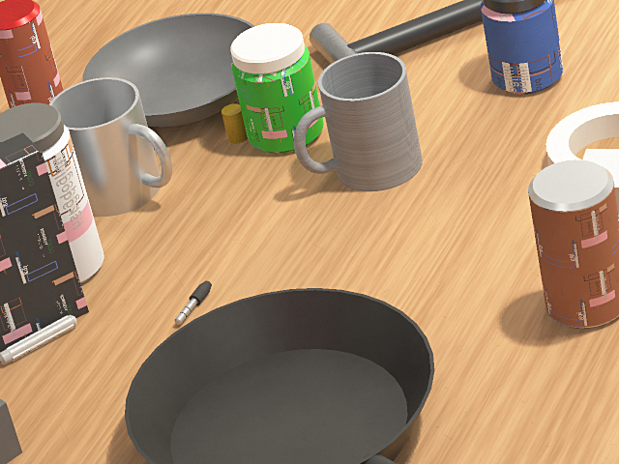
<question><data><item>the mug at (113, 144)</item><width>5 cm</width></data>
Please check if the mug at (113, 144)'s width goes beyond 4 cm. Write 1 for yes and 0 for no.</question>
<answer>1</answer>
